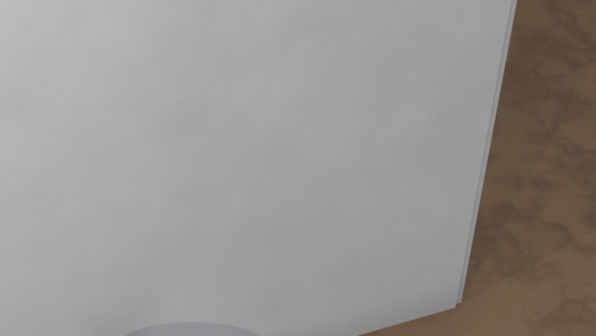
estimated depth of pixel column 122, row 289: 110.8 centimeters.
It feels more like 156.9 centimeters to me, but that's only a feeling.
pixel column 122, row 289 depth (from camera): 110.8 centimeters.
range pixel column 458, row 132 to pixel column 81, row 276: 30.4 centimeters.
